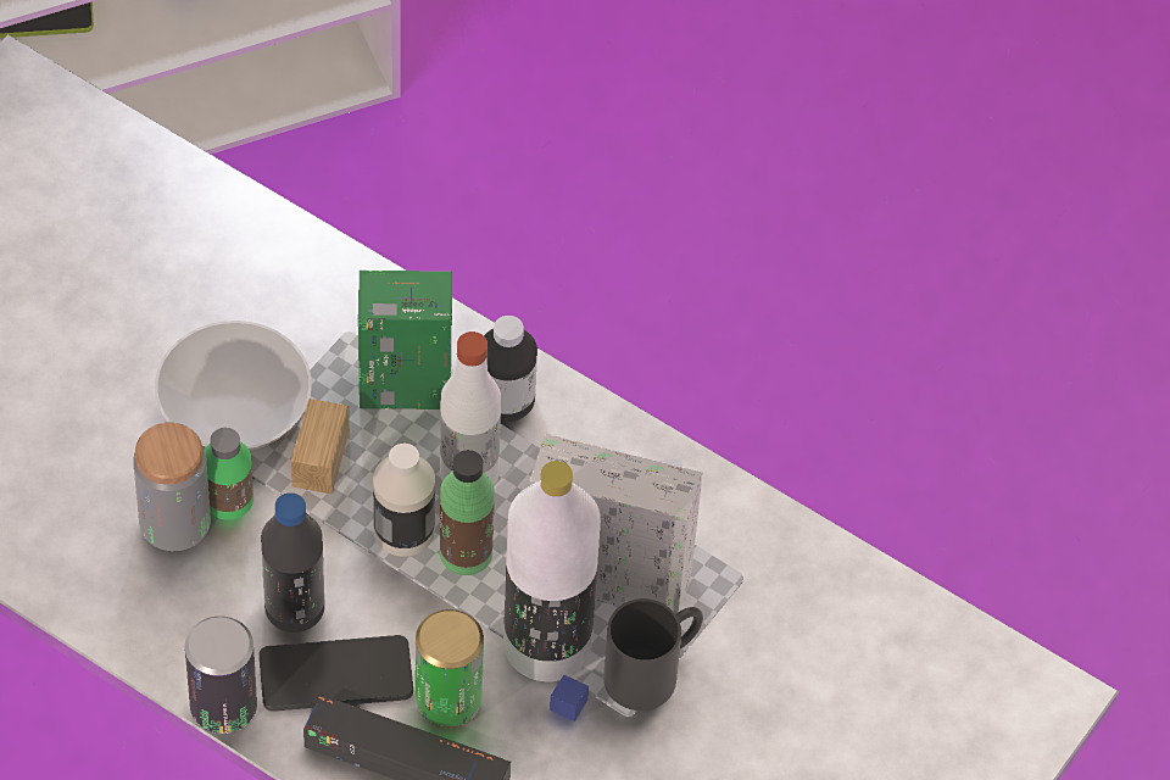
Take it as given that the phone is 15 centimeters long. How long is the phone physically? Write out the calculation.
True size ≈ 15.0 cm (your figure)
Answer: 15.0 cm
